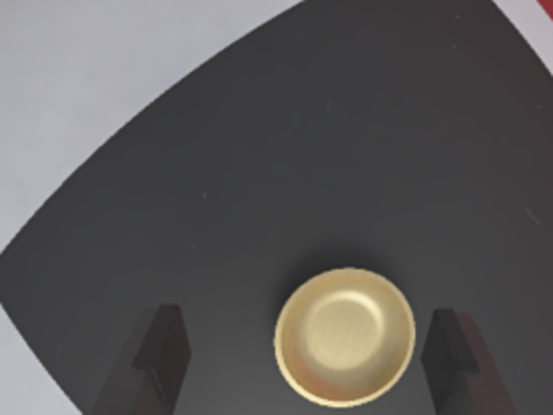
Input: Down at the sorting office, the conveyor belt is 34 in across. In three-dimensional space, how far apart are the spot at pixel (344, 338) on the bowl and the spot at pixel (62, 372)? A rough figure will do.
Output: That's roughly 7 in.
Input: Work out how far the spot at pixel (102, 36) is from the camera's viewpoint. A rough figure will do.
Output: Its depth is about 9 in.
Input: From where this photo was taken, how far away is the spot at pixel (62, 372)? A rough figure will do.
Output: I'd estimate 8 in.
